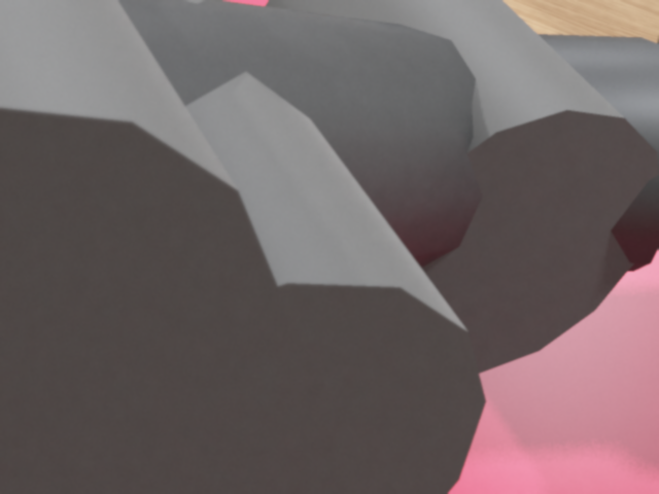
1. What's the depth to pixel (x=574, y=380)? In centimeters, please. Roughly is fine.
53 centimeters
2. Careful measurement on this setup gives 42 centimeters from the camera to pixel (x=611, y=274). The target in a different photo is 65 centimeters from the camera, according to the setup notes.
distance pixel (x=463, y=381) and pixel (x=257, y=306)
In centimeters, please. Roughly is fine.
5 centimeters
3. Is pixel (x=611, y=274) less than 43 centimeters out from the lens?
yes
